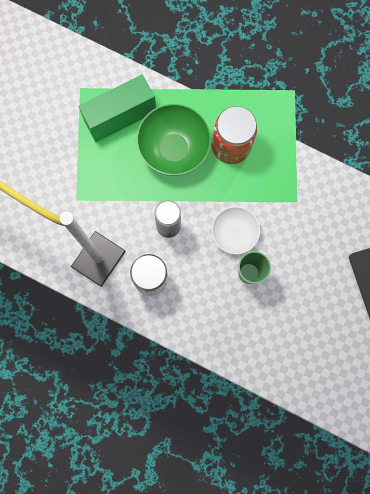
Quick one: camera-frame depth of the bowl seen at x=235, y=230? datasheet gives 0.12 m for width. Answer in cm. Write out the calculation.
Actual size = 12.0 cm (given)
Opposite edges: (218, 213), (252, 247)
Size in pixels = sqrt((252 - 218)^2 + (247 - 213)^2) = 48 px
Focal length: about 650 px
Distance = focal length * actual size / size in pixels = 650 * 12.0 / 48 = 162.5 cm
